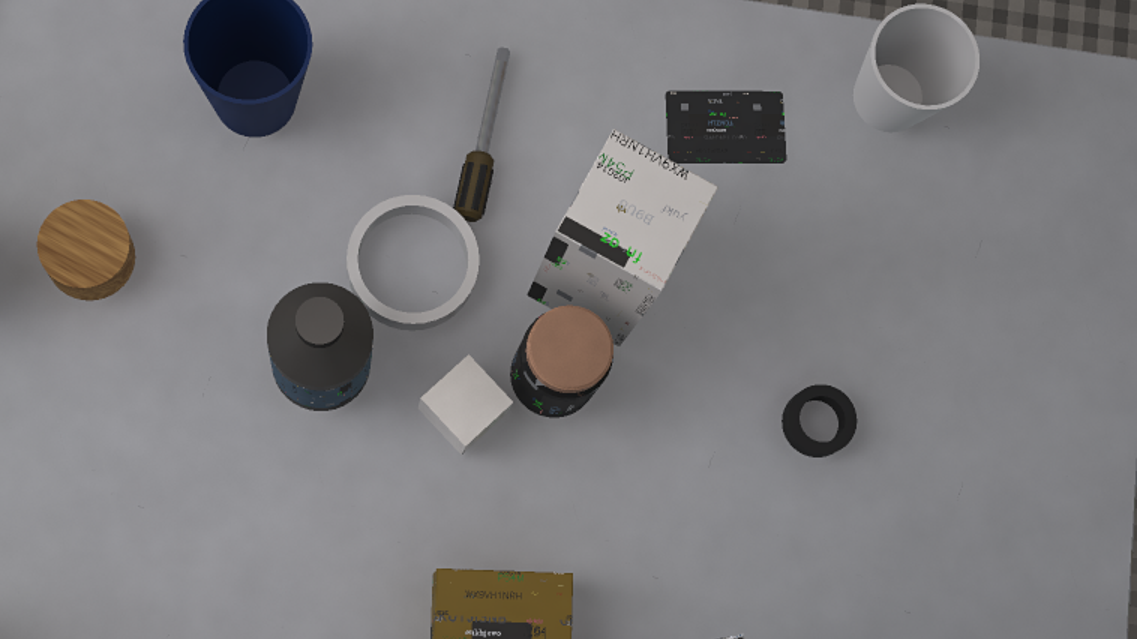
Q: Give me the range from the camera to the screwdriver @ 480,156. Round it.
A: roughly 1.4 m
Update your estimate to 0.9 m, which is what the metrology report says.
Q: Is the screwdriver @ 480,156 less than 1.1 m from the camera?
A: yes
